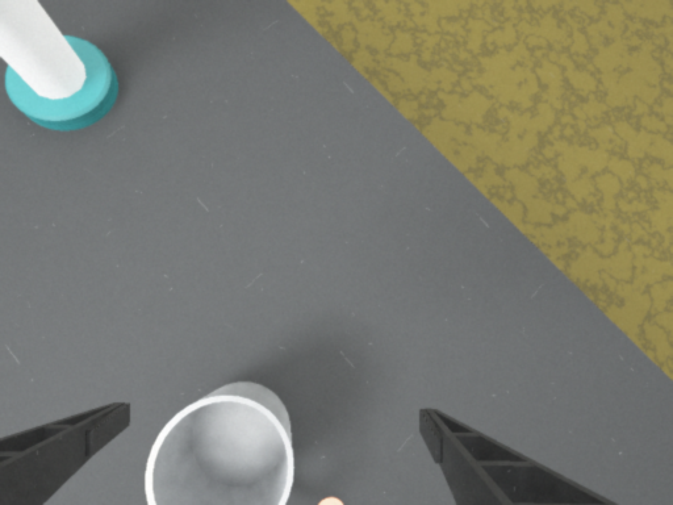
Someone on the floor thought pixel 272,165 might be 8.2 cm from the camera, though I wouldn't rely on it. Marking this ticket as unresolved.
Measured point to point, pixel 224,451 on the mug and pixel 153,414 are 6.6 cm apart.
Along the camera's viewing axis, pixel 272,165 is 39.8 cm out.
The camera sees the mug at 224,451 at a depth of 33.1 cm.
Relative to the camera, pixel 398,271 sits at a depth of 38.9 cm.
